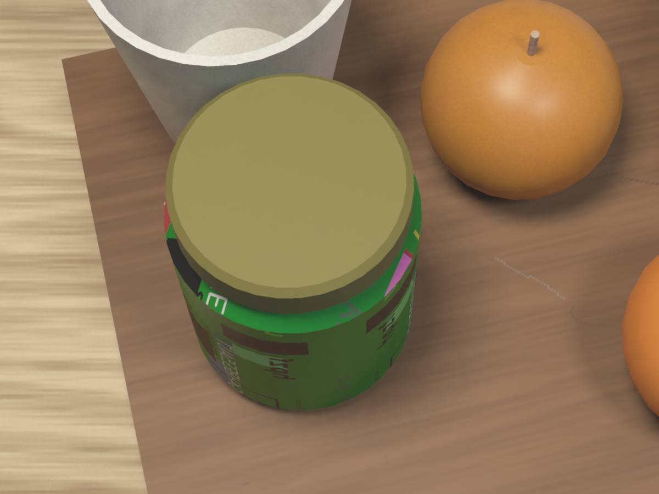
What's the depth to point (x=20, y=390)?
Estimated at 43.3 centimetres.
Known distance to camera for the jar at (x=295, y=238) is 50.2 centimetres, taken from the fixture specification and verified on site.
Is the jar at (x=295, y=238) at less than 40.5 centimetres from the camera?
No.
